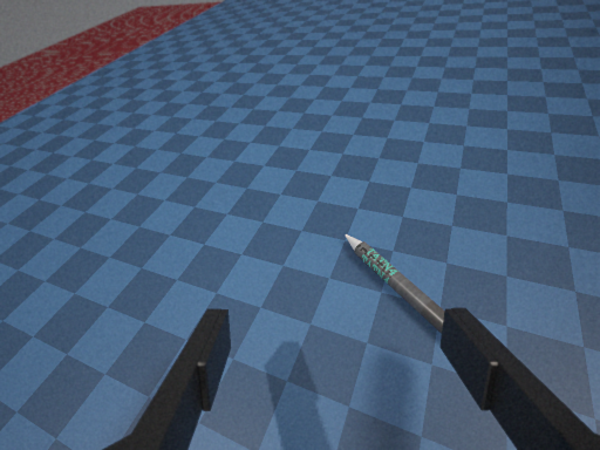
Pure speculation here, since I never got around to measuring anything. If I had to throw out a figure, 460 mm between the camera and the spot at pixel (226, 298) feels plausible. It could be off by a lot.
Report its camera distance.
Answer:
173 mm.
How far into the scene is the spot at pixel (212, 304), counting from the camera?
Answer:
172 mm.
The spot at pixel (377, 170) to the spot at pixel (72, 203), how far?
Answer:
238 mm.
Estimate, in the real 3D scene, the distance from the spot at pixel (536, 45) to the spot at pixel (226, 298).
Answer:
402 mm.
